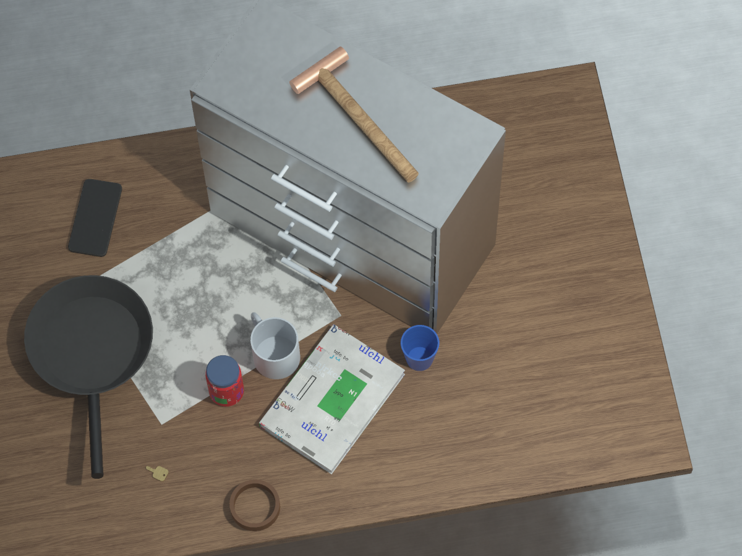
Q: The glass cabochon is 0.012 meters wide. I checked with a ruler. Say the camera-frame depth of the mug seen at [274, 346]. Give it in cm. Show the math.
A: Actual span ≈ 9.1 cm
Opposite edges: (251, 345), (298, 345)
Span in the image = 298 - 251 = 47 px
Focal length ≈ 2350 px
Distance = focal length × actual span / span in the image = 2350 × 9.1 / 47 = 455.0 cm
